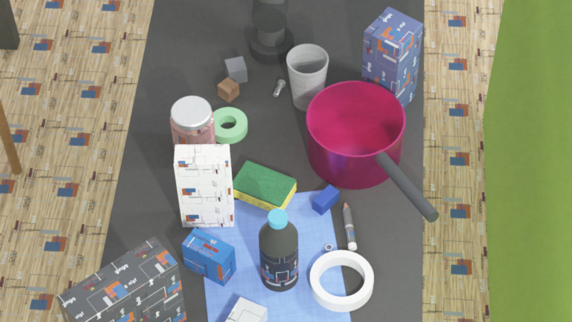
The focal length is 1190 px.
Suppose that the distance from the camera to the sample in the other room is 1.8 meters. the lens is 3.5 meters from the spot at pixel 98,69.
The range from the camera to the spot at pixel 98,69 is 3.5 meters.
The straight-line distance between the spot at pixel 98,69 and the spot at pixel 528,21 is 1.44 meters.
